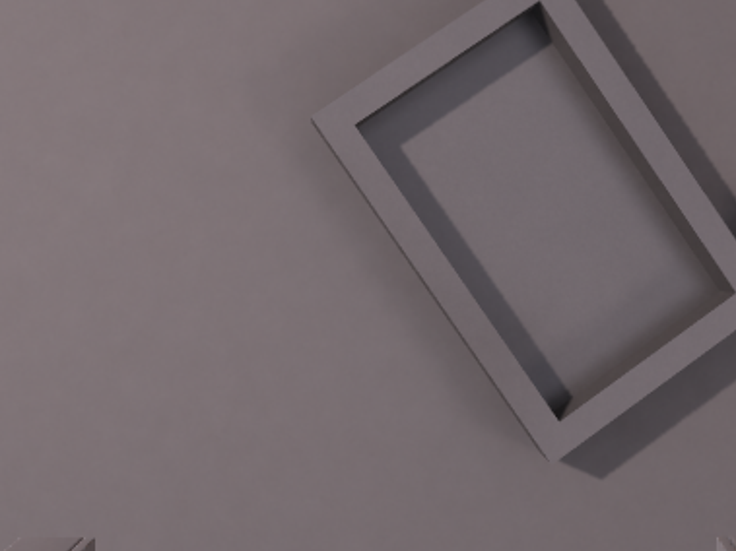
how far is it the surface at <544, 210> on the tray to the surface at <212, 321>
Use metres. 0.082
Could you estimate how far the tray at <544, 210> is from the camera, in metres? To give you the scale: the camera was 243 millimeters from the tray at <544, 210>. 0.243
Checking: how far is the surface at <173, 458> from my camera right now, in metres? 0.245
